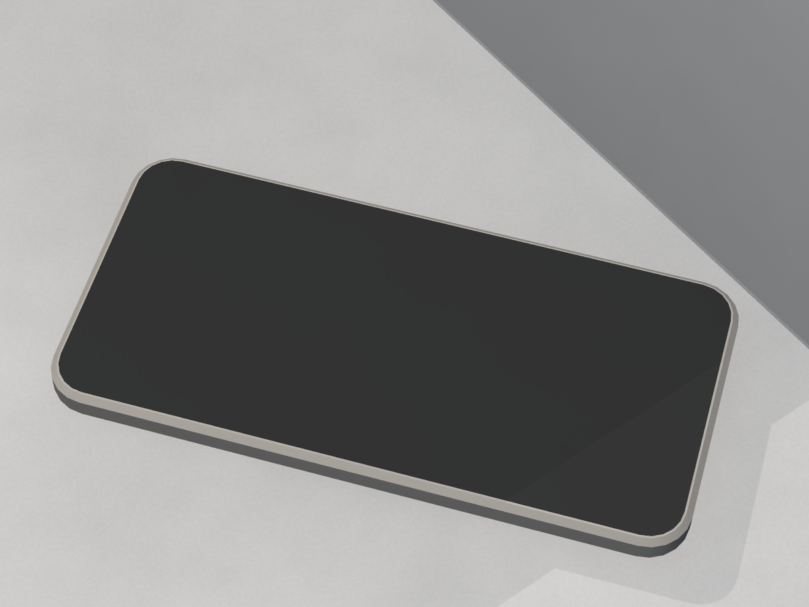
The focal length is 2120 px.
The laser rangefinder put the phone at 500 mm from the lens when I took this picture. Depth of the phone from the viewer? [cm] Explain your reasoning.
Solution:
Distance ≈ 50.0 cm (from the question)
No estimate is needed, so the answer is 50.0 cm.
